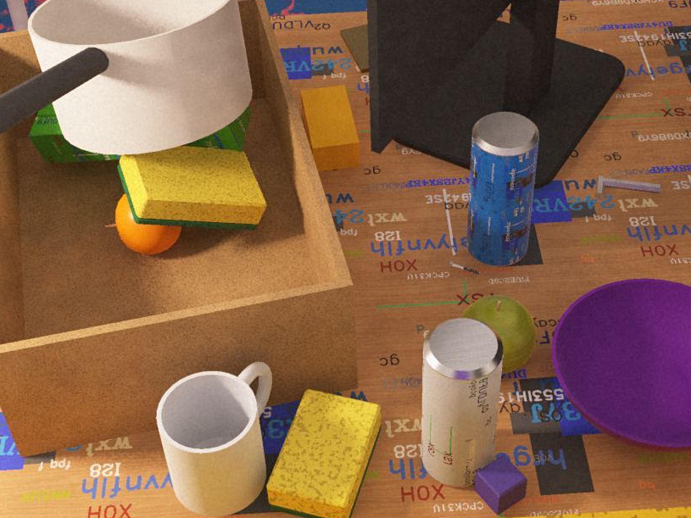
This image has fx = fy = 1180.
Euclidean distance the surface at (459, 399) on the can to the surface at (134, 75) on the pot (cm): 35.5
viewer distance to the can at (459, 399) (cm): 78
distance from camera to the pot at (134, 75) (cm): 90.3
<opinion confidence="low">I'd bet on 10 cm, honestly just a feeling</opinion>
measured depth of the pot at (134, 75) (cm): 90.3
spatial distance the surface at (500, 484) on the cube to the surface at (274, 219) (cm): 34.3
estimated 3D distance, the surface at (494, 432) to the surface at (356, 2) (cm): 200.5
